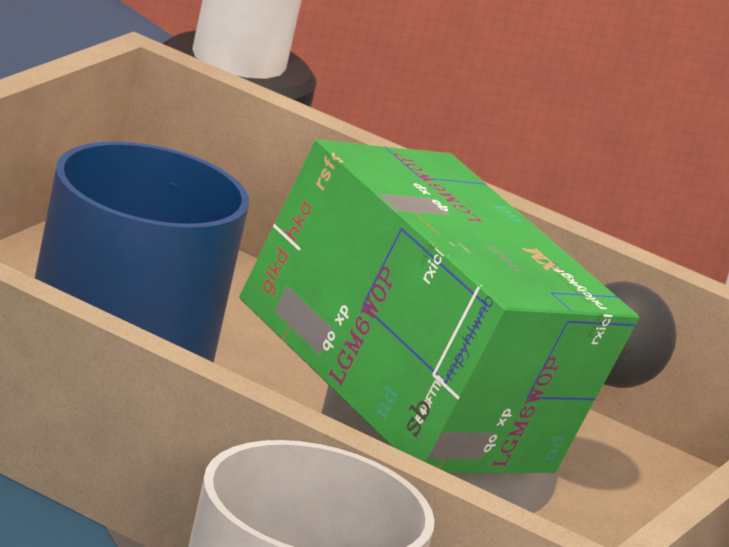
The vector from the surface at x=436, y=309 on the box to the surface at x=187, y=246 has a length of 0.123m.
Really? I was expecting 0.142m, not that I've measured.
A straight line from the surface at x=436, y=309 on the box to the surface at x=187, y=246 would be 0.123m long.
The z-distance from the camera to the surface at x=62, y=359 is 1.18m.
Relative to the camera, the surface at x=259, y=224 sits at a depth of 1.423m.
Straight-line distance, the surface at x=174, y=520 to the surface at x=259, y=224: 0.274m.
